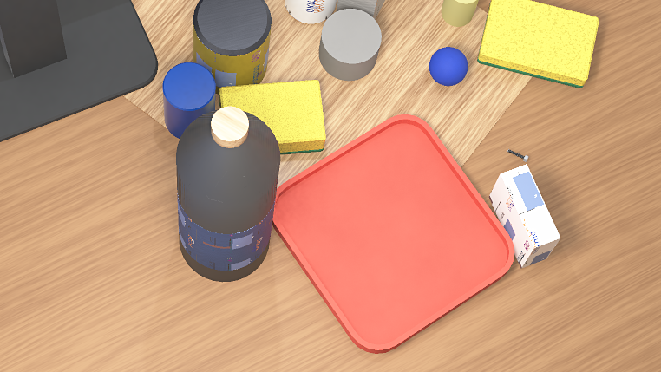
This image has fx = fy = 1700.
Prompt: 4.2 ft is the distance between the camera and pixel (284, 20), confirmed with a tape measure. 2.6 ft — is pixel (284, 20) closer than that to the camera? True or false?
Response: False.

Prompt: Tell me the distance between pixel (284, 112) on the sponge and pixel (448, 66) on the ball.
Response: About 0.4 ft.

